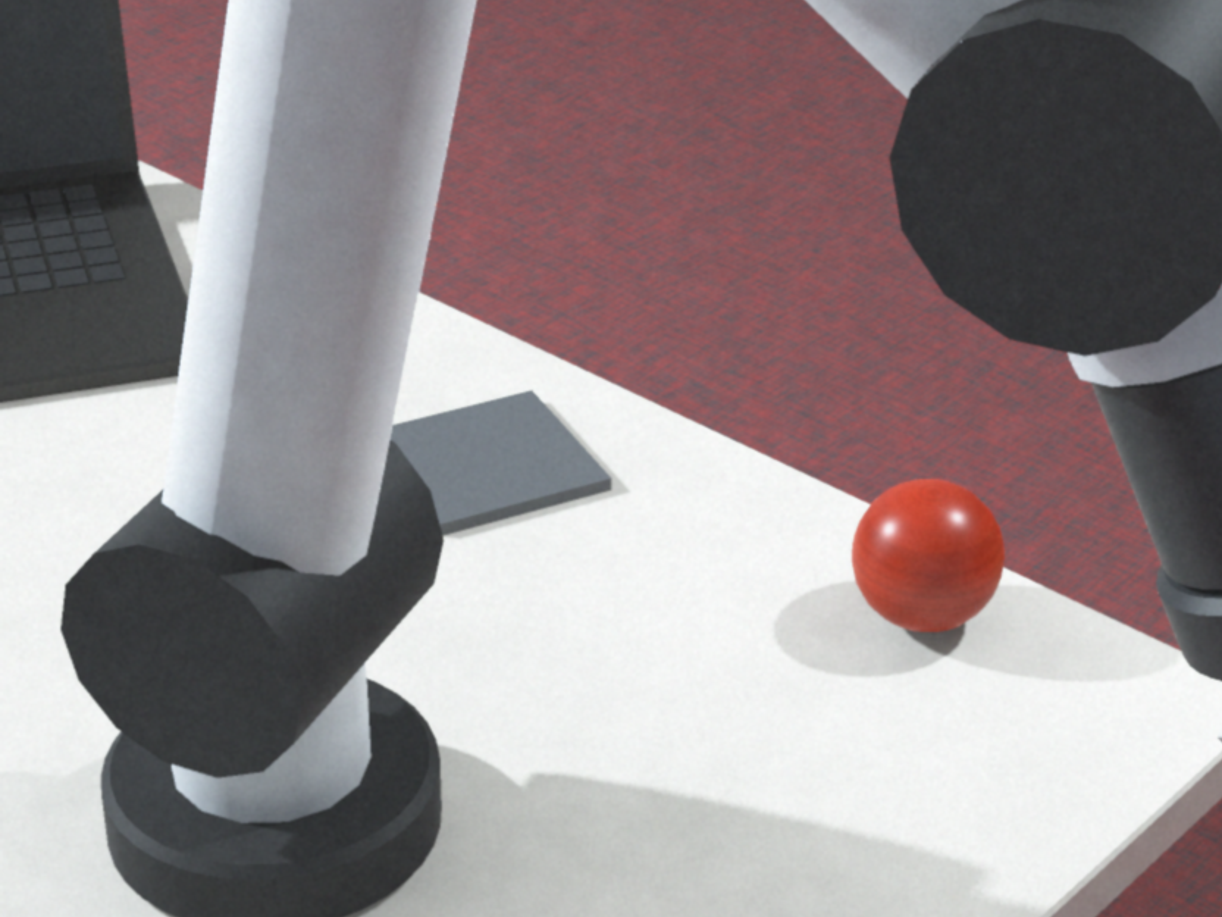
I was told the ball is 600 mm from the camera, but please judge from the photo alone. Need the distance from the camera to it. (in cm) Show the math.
True size: about 6.8 cm
Edges: (851, 555), (1003, 555)
Apparent size = 1003 - 851 = 152 px
Focal length: about 2740 px
Distance from the camera = focal length * true size / apparent size = 2740 * 6.8 / 152 = 122.6 cm
